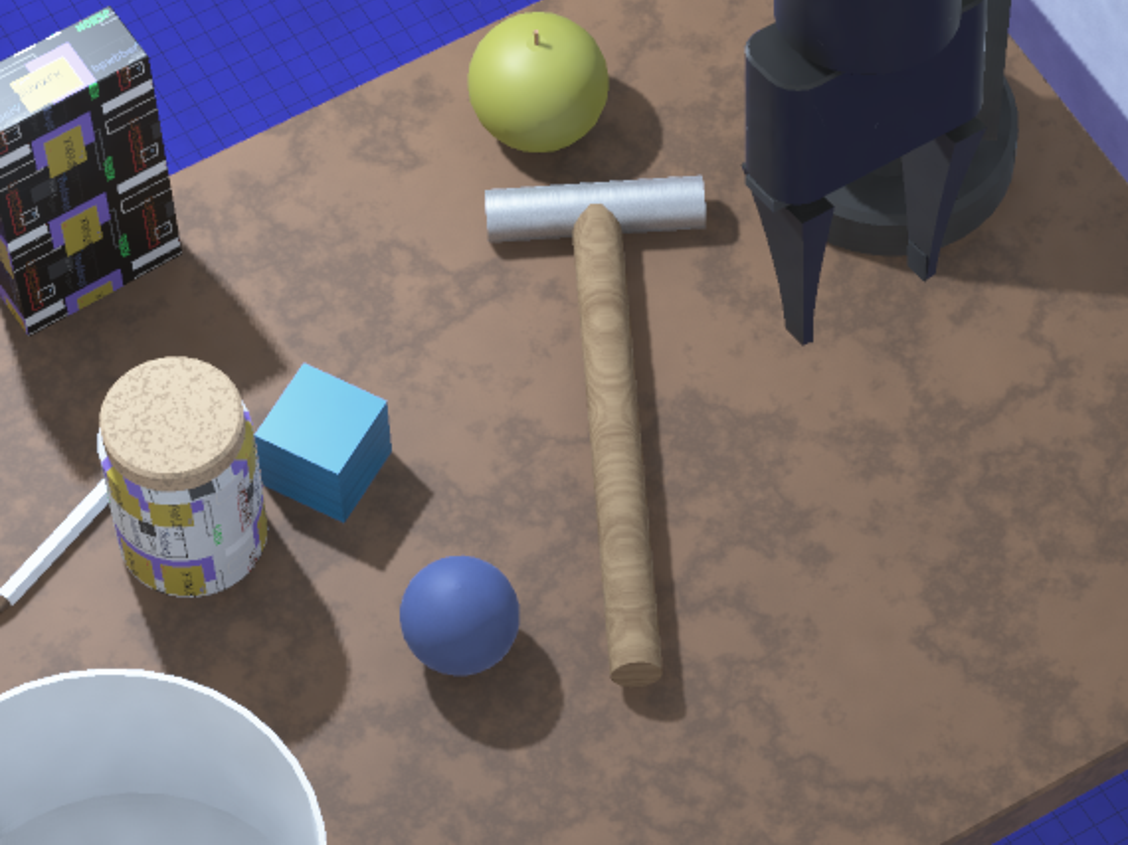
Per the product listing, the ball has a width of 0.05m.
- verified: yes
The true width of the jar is 0.06m.
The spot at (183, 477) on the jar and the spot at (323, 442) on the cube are 0.09m apart.
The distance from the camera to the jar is 1.75m.
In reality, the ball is 0.05m wide.
